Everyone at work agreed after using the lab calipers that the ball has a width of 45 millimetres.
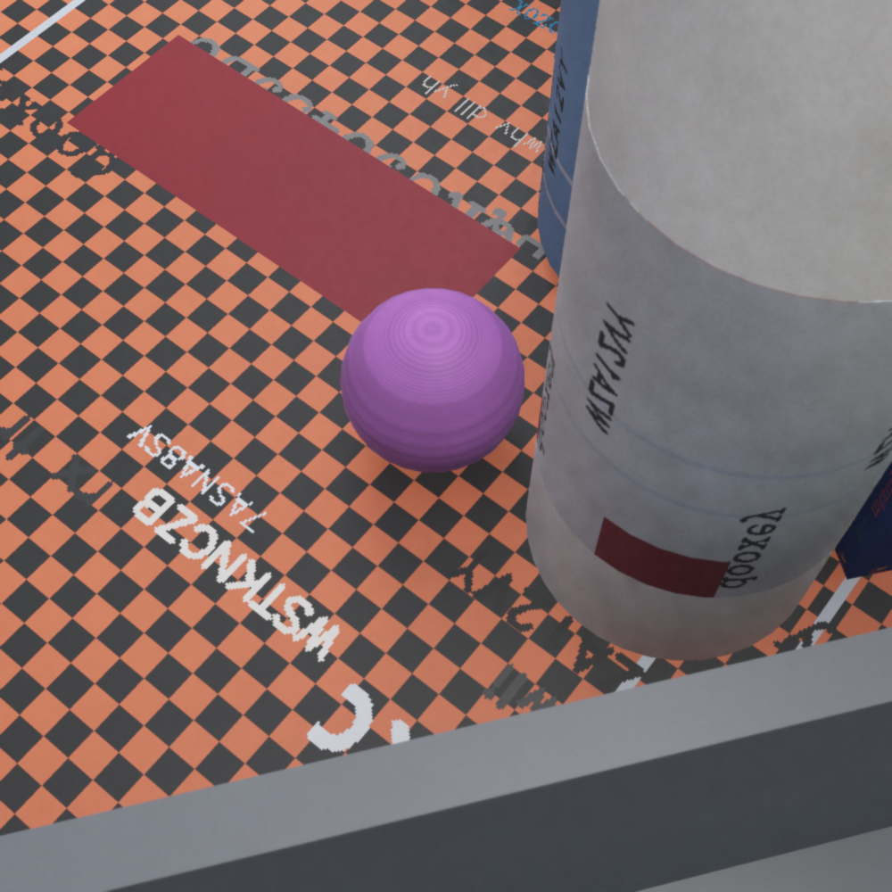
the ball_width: 45 millimetres
